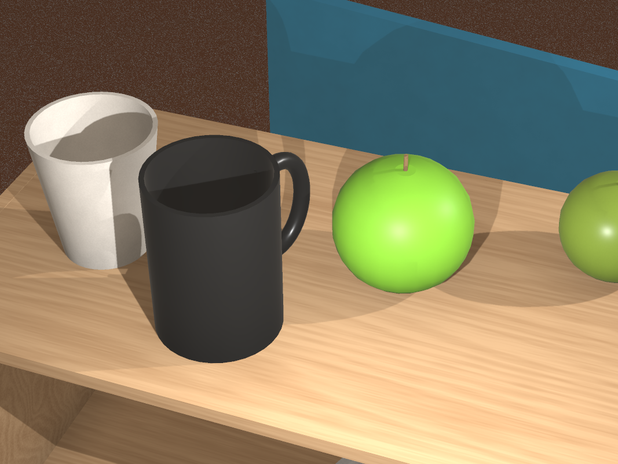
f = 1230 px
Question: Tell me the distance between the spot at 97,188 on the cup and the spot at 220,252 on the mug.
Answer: 105 mm

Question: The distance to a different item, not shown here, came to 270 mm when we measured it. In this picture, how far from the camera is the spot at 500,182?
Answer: 816 mm

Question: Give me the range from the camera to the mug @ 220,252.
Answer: 636 mm

